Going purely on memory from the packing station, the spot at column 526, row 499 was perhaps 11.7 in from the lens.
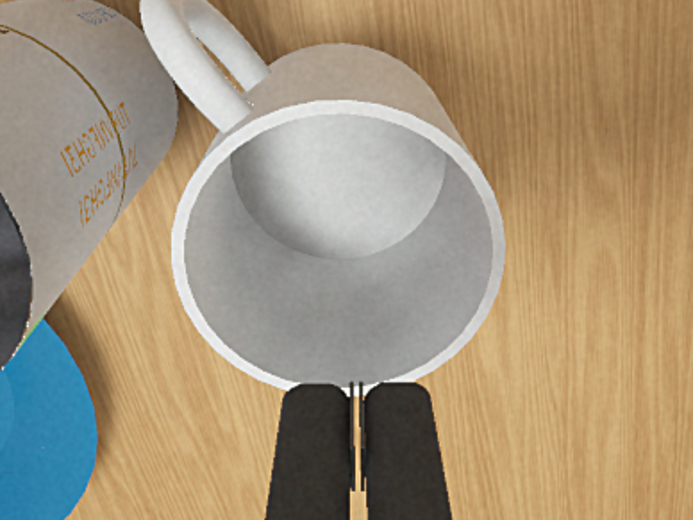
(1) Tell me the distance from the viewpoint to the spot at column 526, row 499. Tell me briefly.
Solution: Around 12 in.
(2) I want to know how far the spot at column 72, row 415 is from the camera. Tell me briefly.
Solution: Somewhere near 10.2 in.
